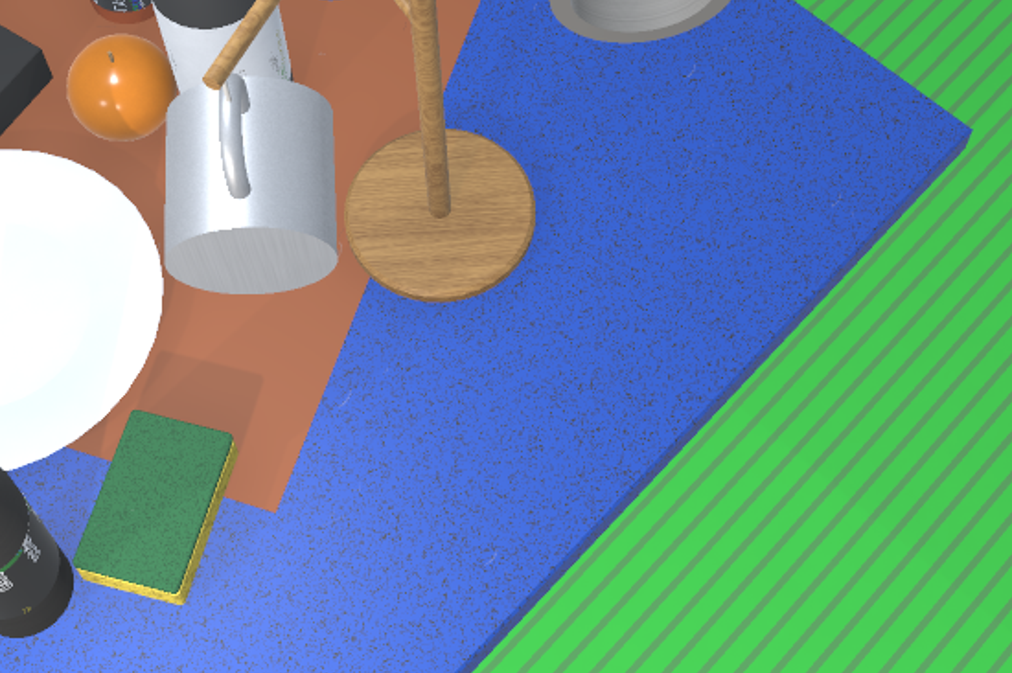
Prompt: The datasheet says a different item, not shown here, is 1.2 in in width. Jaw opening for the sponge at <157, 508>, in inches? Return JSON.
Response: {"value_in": 2.8}

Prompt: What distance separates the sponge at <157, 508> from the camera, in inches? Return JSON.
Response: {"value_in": 42.8}

